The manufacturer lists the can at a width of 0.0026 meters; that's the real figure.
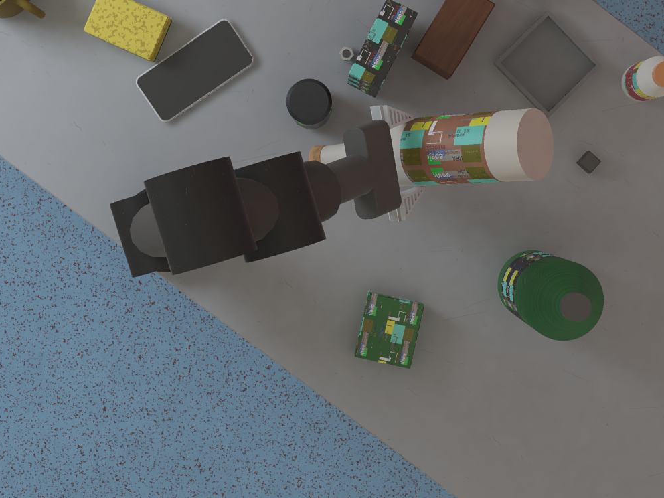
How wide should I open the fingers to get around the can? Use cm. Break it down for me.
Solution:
0.0026 meters can't be right, so I'll go by the picture.
Distance ~ 153.6 cm
Edges: (286, 103), (331, 103)
Size in the image = 331 - 286 = 45 px
Focal length ~ 1330 px
Actual size = distance * size in the image / focal length = 153.6 * 45 / 1330 = 5.2 cm
